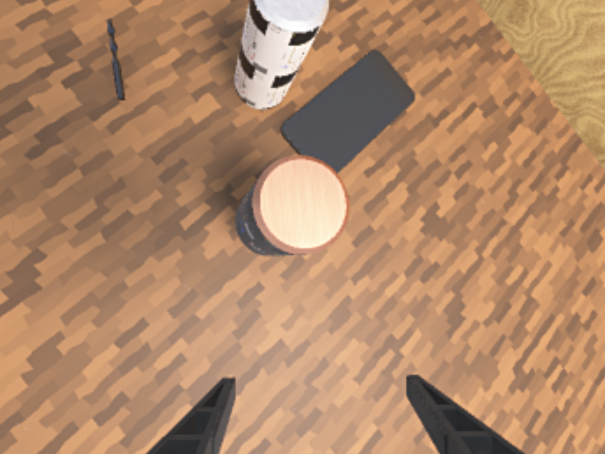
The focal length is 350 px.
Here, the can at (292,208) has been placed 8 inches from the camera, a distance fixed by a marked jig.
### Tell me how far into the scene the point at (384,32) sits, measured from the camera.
14 inches

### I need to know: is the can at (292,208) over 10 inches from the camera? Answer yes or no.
no

